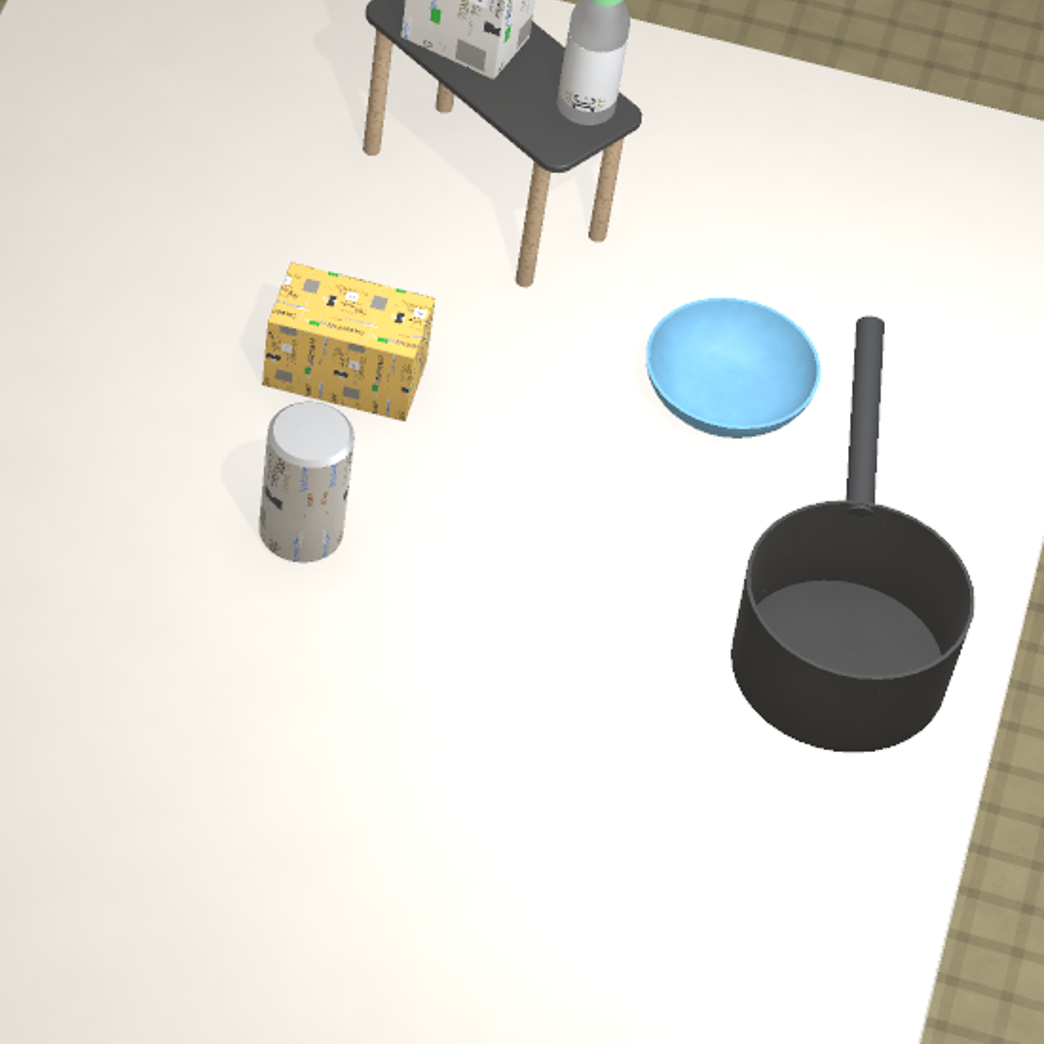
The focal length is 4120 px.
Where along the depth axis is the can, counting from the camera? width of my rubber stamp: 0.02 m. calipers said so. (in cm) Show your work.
True size ≈ 6.5 cm
Edges: (264, 477), (349, 487)
Apparent size = √((349 - 264)² + (487 - 477)²) = 86 px
Distance = focal length × true size / apparent size = 4120 × 6.5 / 86 = 311.4 cm
